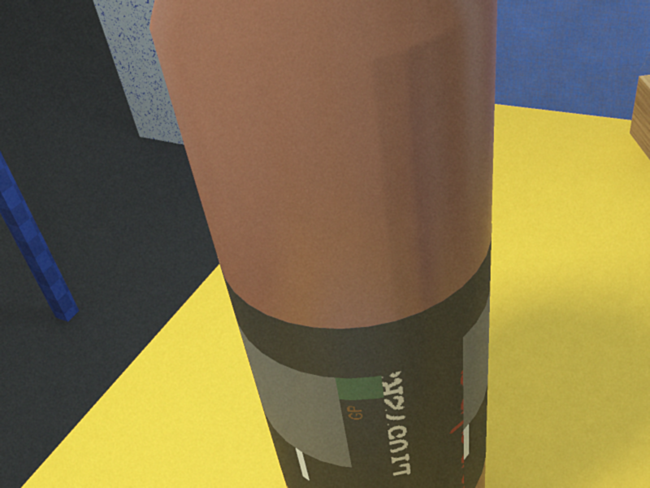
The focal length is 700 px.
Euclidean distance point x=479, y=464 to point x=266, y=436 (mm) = 123
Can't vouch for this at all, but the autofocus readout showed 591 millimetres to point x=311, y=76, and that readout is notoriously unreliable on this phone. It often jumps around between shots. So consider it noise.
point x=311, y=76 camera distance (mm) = 145
